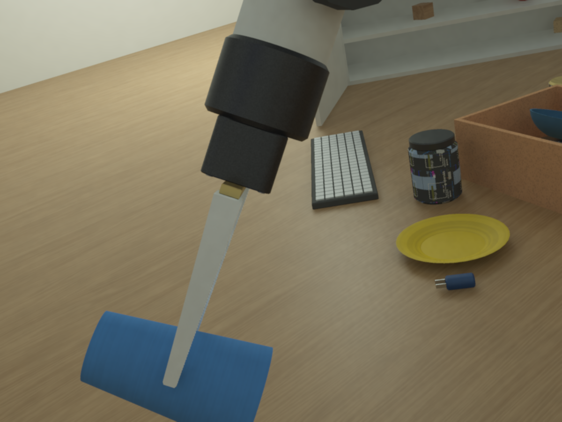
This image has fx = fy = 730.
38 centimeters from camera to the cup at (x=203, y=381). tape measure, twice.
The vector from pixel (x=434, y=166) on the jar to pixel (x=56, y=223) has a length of 71.4 centimeters.
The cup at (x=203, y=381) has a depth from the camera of 38 centimeters.
